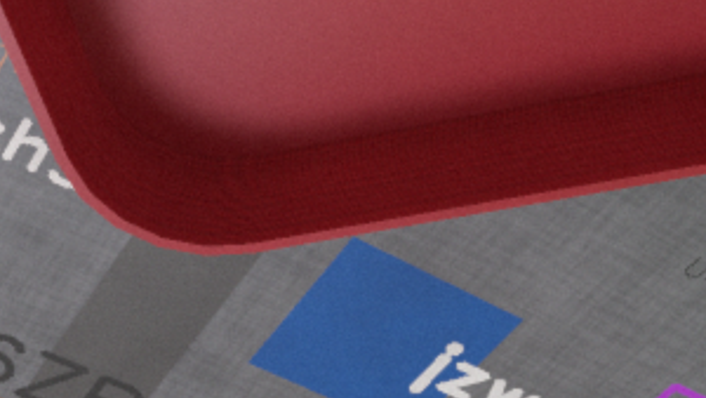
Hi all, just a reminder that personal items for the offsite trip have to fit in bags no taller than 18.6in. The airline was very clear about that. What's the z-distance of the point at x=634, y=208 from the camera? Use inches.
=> 12.4
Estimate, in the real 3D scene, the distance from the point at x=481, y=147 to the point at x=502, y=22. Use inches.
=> 1.2
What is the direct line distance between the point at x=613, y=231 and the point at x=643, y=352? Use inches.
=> 2
